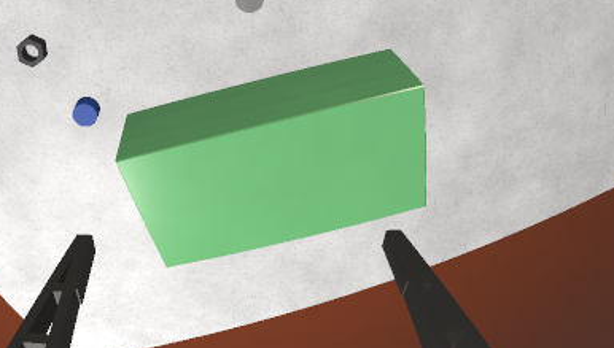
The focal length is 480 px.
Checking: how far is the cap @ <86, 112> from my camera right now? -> about 31.6 cm
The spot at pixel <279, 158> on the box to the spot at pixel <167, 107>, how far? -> about 9.3 cm
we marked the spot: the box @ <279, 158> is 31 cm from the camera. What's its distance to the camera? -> 31 cm
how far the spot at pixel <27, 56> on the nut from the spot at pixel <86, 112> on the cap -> about 6 cm
